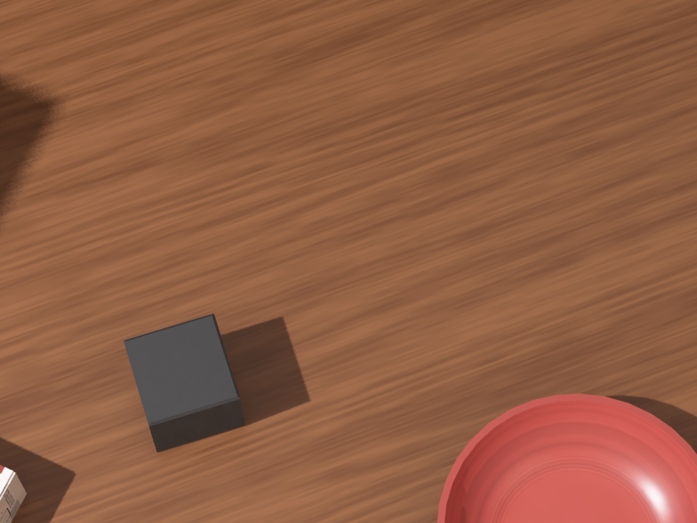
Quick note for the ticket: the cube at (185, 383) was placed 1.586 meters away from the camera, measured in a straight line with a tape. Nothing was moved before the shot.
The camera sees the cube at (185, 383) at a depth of 1.586 meters.
